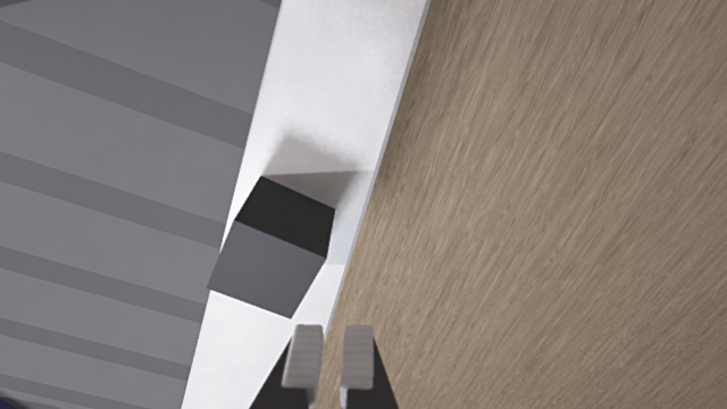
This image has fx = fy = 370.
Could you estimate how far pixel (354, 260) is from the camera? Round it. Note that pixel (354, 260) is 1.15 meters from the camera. From what you told me, 1.15 meters.
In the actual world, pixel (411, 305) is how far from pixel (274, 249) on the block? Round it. I get 1.16 meters.
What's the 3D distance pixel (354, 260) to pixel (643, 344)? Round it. I get 1.06 meters.
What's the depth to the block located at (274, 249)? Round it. The camera is 0.14 meters from the block located at (274, 249).
